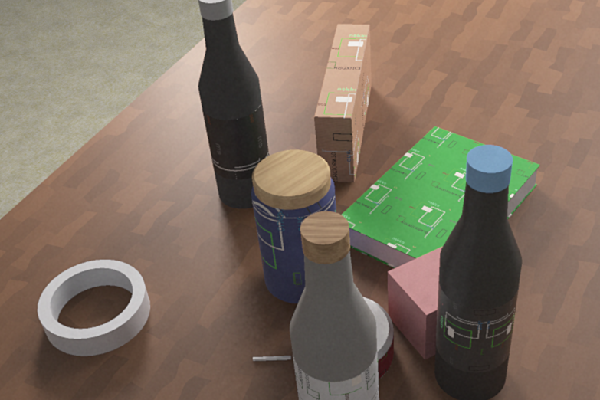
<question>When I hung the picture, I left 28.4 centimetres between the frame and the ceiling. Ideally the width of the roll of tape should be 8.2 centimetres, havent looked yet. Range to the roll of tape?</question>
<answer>73.5 centimetres</answer>
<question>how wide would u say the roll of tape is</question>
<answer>9.6 centimetres</answer>
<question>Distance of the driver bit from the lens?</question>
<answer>73 centimetres</answer>
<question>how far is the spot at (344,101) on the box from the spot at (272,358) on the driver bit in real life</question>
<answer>29 centimetres</answer>
